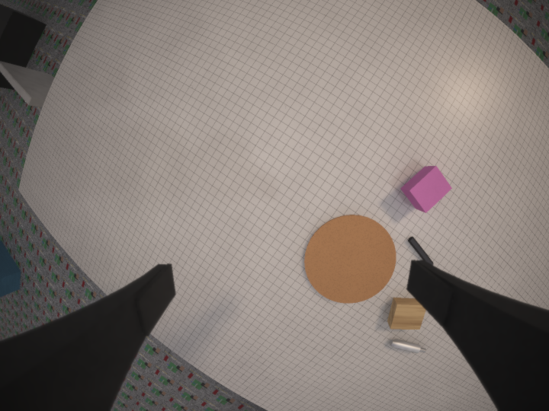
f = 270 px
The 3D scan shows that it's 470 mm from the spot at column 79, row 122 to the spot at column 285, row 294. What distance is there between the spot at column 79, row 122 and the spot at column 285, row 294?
470 mm
